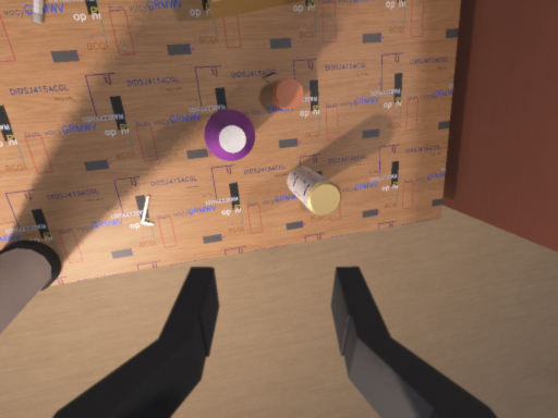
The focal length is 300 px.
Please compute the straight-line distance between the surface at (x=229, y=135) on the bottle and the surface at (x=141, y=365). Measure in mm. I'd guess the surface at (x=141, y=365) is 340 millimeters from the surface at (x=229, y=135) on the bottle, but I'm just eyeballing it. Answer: 292
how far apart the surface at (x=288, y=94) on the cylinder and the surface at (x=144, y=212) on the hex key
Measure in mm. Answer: 311
